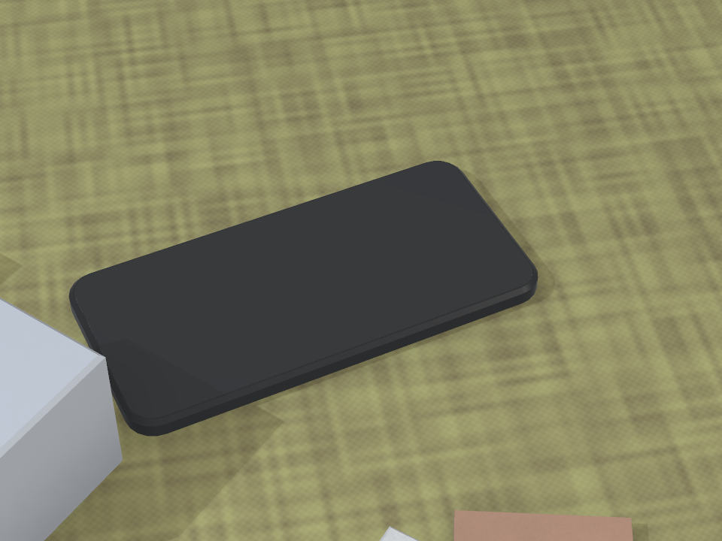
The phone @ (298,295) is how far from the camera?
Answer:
21.7in
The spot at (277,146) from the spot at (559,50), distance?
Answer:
5in
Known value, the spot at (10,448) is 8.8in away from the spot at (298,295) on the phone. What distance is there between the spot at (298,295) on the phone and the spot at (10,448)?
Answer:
8.8in
